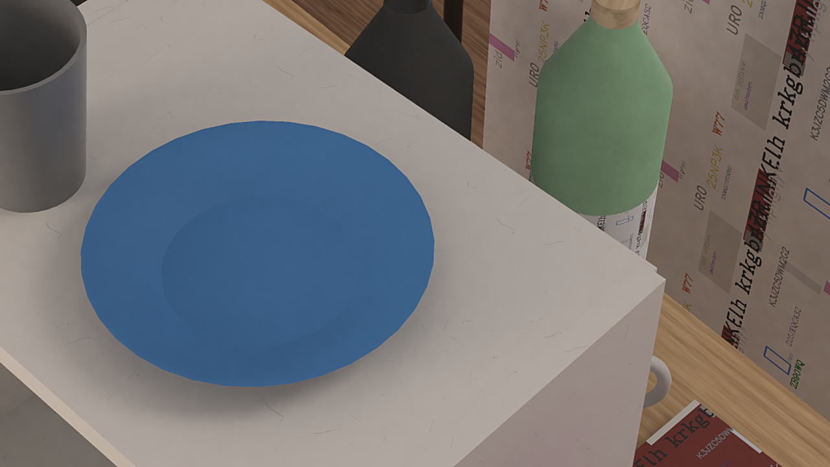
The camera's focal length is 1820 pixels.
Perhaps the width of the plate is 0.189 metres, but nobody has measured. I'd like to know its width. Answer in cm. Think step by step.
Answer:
Depth ≈ 96.1 cm
Edges: (81, 253), (433, 253)
Size in pixels = 433 - 81 = 352 px
Physical size = depth * size in pixels / focal length = 96.1 * 352 / 1820 = 18.6 cm
